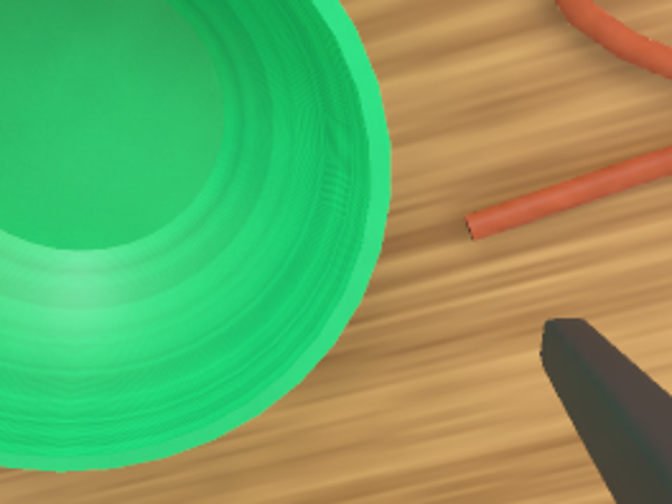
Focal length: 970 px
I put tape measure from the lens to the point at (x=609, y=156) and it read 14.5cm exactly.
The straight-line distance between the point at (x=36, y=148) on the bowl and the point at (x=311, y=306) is 4.5cm.
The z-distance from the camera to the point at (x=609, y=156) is 14.5cm.
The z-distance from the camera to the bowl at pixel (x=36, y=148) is 13.2cm.
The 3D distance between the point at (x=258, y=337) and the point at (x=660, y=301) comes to 6.6cm.
